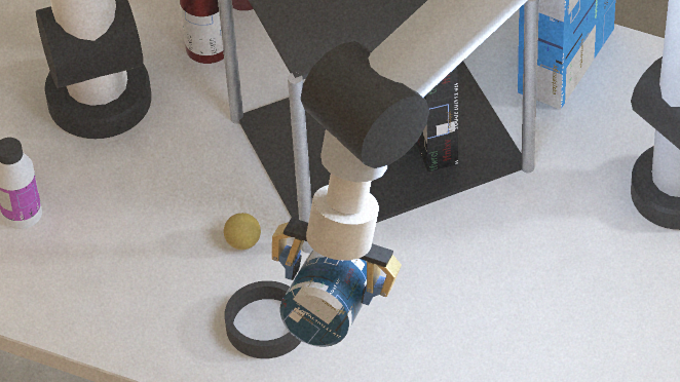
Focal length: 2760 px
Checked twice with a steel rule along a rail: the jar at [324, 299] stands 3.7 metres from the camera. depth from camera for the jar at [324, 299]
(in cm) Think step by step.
Distance ≈ 370.0 cm (as stated)
Answer: 370.0 cm
